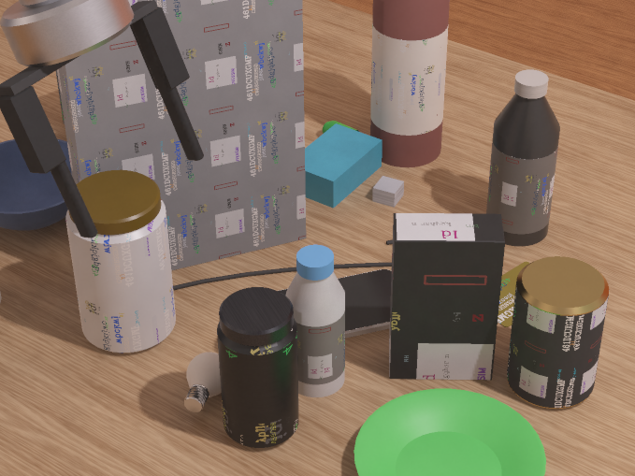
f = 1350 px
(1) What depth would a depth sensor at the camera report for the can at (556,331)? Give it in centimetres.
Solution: 106.7
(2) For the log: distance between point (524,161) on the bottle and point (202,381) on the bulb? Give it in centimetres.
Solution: 36.6
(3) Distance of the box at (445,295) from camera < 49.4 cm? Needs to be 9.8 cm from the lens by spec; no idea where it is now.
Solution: no
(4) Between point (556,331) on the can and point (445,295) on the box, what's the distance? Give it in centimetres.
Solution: 9.4
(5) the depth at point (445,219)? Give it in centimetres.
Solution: 108.6
